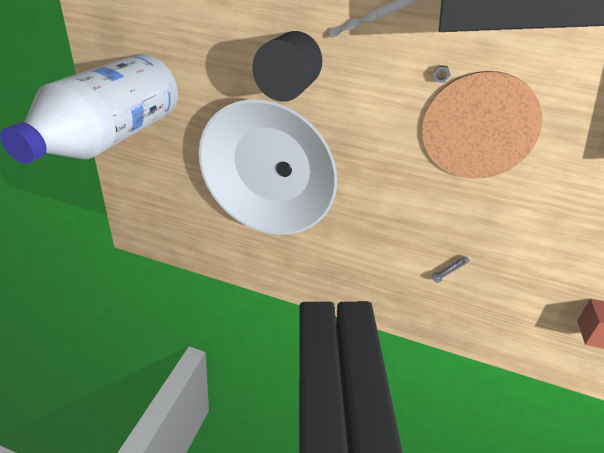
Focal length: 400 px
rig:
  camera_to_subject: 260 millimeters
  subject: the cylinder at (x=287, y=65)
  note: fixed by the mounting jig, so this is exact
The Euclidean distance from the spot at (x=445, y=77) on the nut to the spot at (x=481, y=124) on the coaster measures 42 millimeters.
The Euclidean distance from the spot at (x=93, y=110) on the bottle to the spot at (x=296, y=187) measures 164 millimeters.
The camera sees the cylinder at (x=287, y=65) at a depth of 260 millimeters.
